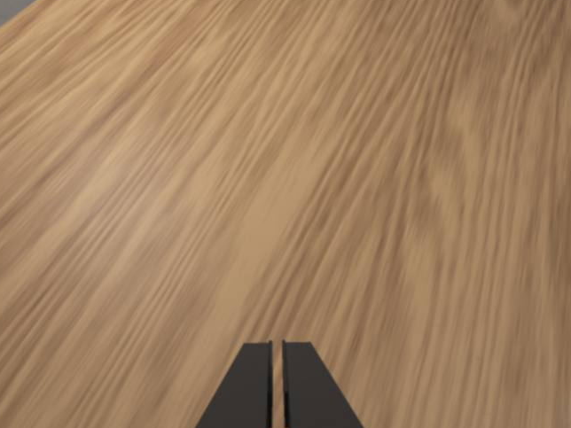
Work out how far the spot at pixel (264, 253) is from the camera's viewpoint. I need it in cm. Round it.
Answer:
41 cm
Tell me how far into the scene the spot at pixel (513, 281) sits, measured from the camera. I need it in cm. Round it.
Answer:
43 cm
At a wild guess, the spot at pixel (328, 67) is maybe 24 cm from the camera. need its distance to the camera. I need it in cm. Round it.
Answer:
56 cm
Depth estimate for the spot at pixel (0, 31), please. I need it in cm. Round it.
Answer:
53 cm
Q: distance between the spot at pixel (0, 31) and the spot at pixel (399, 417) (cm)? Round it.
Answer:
51 cm
